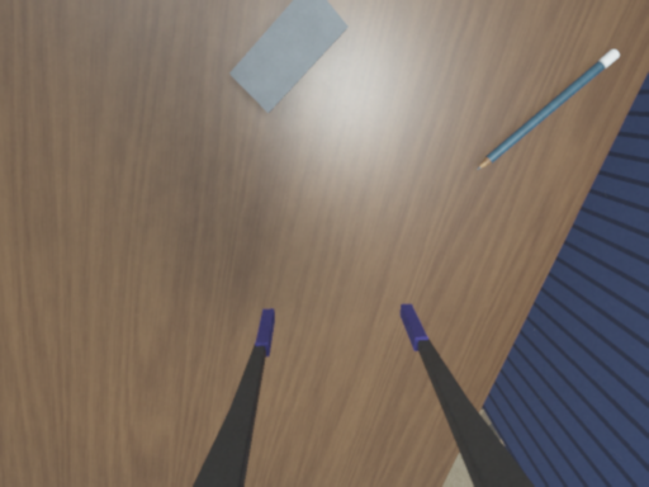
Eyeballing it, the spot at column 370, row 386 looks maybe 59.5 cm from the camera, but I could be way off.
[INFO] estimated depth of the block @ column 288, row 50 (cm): 24
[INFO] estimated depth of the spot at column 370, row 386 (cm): 36.7
